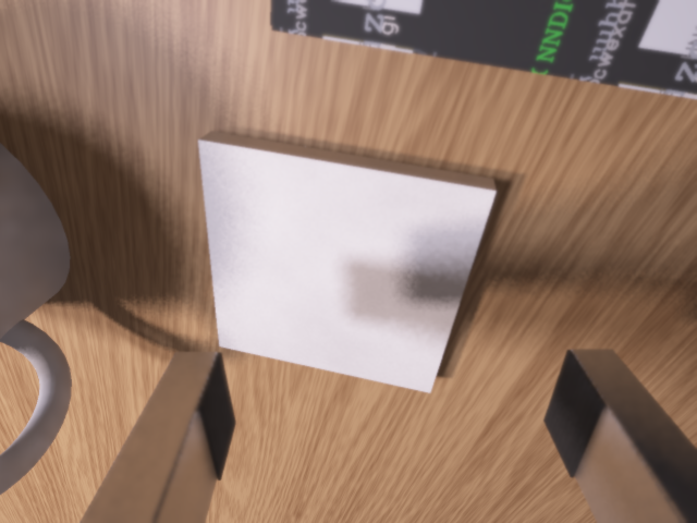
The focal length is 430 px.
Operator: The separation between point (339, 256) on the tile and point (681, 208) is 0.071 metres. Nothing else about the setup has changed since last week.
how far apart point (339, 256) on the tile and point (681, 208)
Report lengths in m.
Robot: 0.071 metres.
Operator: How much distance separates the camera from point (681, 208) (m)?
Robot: 0.087 metres.
